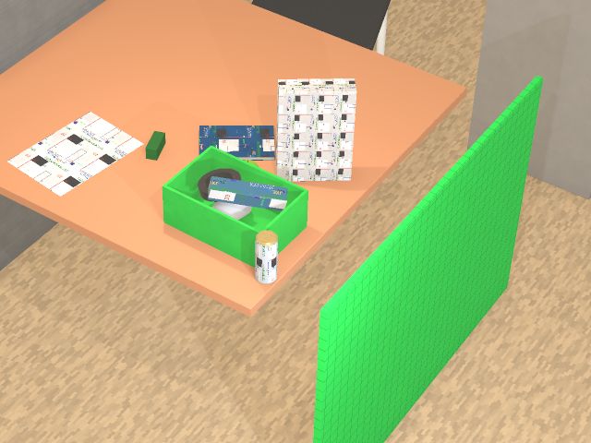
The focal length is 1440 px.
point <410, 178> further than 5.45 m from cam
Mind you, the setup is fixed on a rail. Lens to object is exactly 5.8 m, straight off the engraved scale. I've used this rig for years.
yes
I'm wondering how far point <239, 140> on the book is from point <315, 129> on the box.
It comes to 0.35 m.
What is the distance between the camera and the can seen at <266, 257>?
Depth: 4.07 m.
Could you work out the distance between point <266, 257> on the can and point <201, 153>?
I get 0.47 m.
